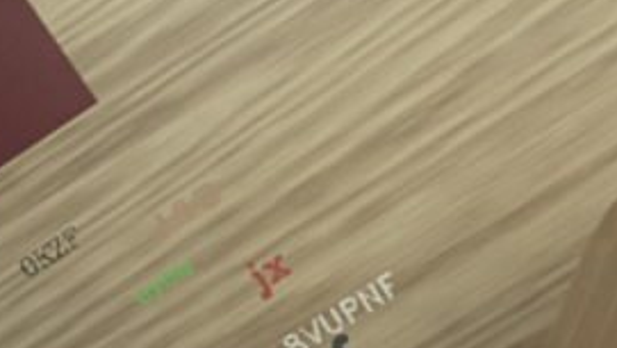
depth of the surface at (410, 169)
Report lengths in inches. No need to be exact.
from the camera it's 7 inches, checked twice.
7 inches
